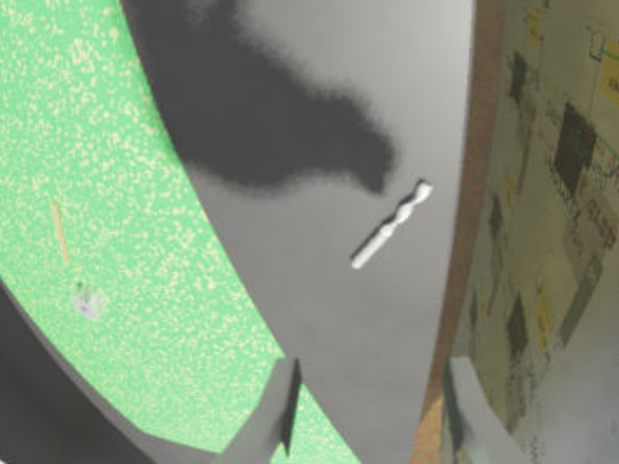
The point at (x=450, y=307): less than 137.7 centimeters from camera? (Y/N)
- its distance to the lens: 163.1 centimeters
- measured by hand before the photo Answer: N
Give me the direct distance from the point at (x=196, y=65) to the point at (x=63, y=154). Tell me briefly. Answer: It comes to 16.5 centimeters.
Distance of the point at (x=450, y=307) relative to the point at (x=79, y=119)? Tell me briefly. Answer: 164.5 centimeters
